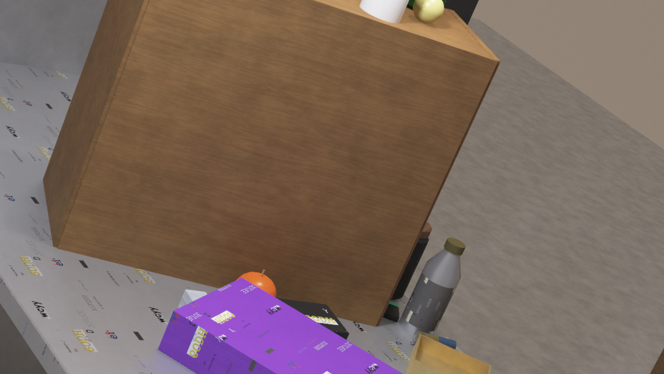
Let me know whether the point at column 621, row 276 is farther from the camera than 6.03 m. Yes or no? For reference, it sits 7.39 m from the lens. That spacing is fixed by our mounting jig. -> Yes.
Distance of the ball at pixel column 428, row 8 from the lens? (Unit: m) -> 2.9
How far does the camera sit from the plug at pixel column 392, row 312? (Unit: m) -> 3.16
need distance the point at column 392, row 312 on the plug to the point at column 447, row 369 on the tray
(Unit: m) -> 0.2
